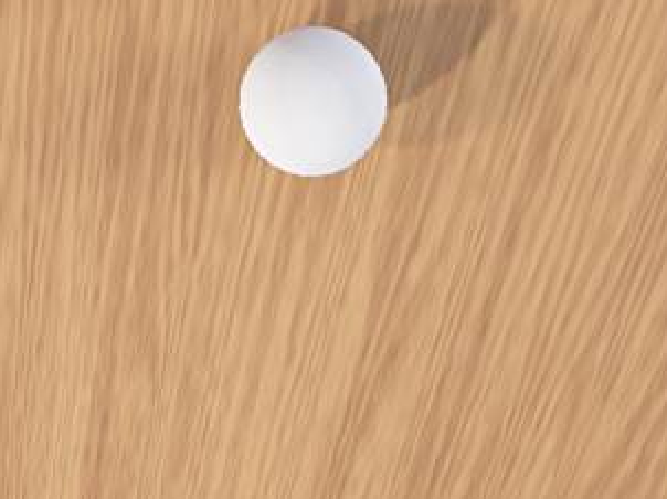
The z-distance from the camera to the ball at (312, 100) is 7.2 inches.
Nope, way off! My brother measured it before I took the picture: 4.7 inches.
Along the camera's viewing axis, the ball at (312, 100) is 4.7 inches out.
